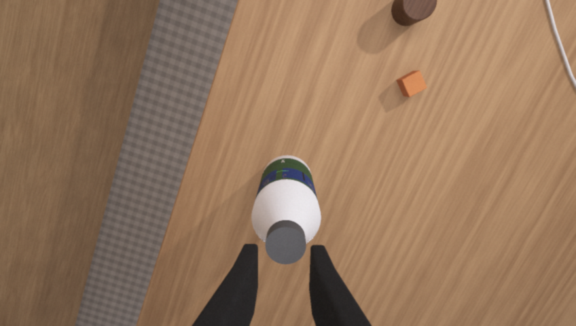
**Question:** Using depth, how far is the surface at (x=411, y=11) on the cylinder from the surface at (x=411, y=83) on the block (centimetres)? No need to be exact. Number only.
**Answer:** 7

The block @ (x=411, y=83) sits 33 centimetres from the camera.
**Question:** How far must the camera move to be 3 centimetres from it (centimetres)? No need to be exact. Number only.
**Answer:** 30

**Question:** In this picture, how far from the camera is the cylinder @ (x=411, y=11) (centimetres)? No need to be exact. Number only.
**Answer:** 30

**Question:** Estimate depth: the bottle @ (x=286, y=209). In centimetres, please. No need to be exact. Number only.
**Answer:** 24

